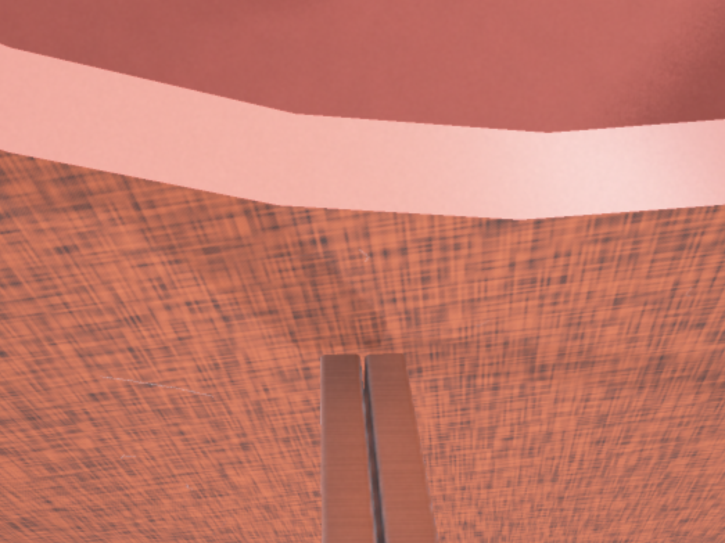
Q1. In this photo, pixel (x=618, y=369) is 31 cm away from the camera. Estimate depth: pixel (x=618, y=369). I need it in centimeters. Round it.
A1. 31 cm

